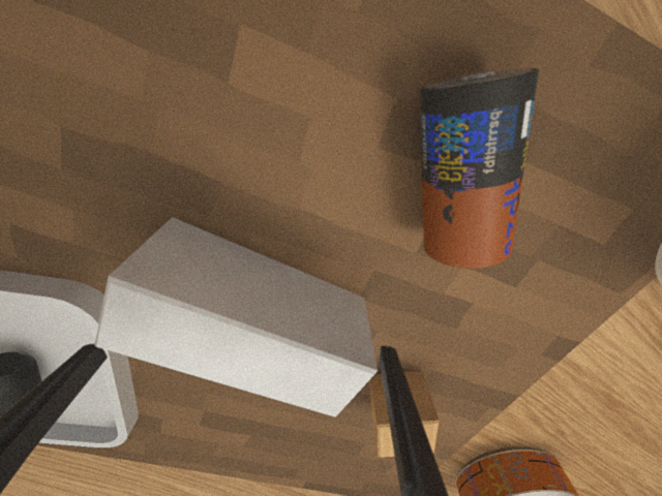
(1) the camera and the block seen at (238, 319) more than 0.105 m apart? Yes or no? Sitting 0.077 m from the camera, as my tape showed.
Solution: no
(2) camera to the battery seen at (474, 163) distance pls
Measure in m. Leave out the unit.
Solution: 0.068
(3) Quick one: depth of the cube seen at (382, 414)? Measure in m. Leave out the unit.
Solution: 0.122
